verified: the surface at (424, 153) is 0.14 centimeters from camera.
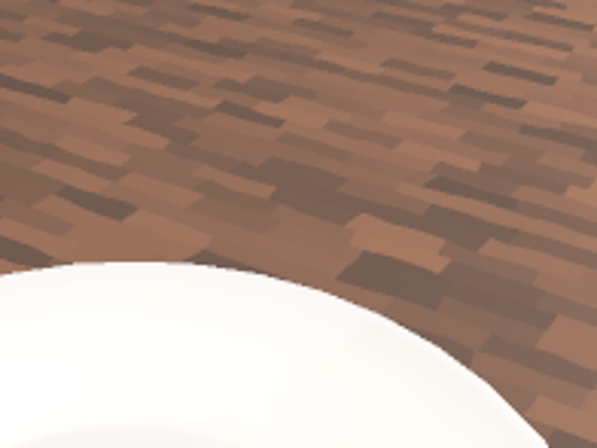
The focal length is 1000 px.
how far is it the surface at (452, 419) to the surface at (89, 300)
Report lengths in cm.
Straight line: 9.4 centimeters.

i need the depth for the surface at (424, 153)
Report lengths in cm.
About 36 centimeters, going by the photo. Is 0.14 centimeters a typo?

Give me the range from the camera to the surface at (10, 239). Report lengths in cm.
Estimated at 30.4 centimeters.

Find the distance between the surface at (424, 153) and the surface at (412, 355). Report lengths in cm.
Close to 13.7 centimeters.

